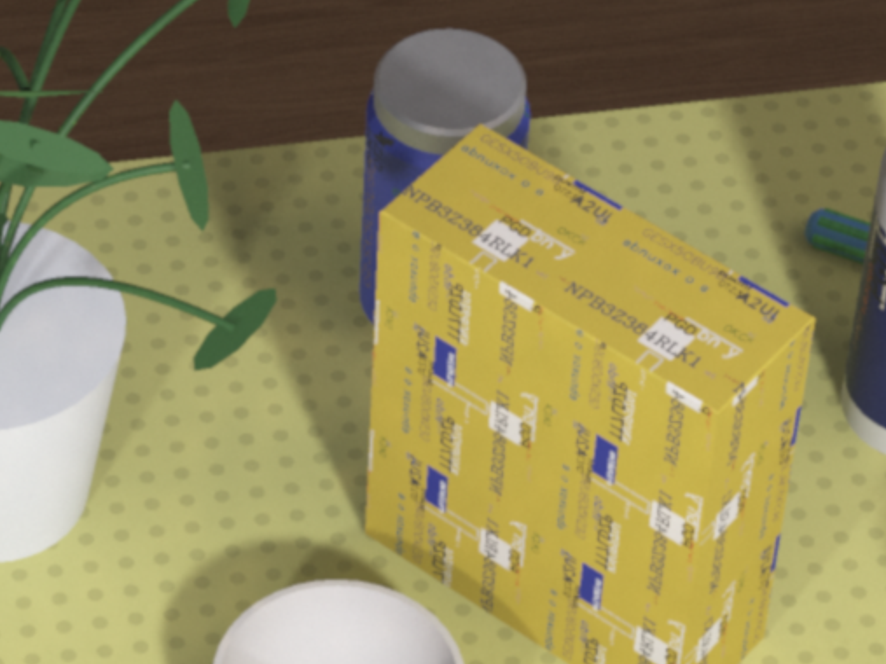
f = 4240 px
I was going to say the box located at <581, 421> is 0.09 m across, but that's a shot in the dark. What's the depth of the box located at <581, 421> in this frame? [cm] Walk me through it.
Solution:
Real size ~ 18.4 cm
Edge pixels: (377, 311), (779, 544)
Apparent size = sqrt((779 - 377)**2 + (544 - 311)**2) = 465 px
Distance from the camera = focal length * real size / apparent size = 4240 * 18.4 / 465 = 167.8 cm
